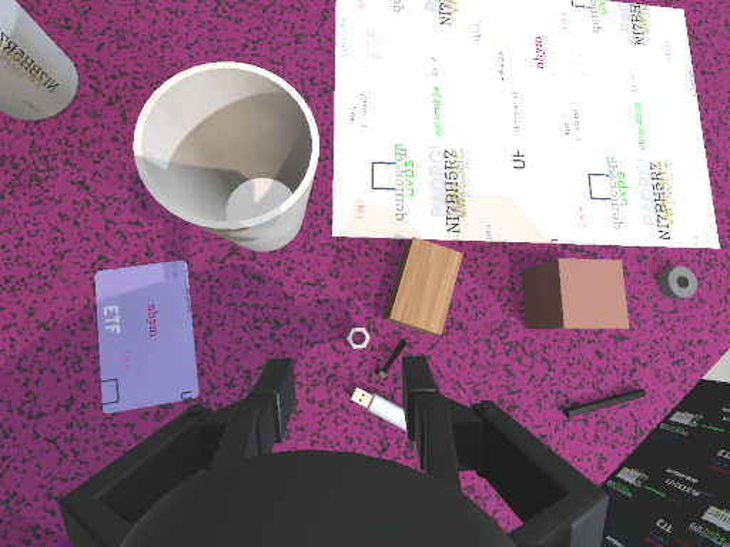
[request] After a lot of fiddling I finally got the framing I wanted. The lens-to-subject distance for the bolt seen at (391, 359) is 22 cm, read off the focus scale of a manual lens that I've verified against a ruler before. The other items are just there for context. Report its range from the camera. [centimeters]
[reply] 22 cm, going by the figure you gave.
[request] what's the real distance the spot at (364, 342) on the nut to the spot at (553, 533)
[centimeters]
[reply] 15.6 cm
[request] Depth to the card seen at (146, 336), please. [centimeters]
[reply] 21 cm.
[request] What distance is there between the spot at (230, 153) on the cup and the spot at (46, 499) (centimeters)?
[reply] I get 20.6 cm.
